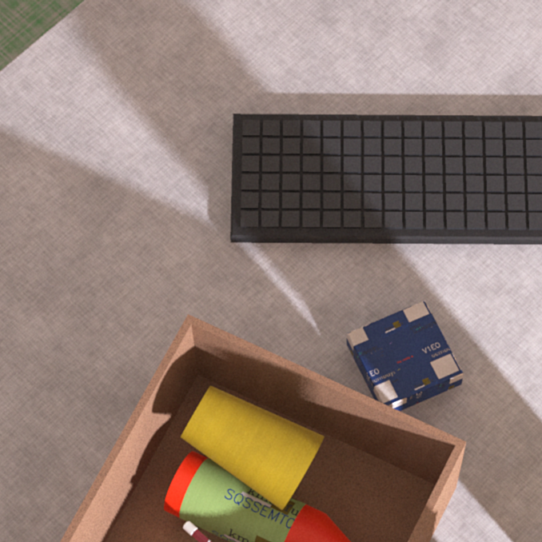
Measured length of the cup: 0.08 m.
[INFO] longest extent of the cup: 0.08 m
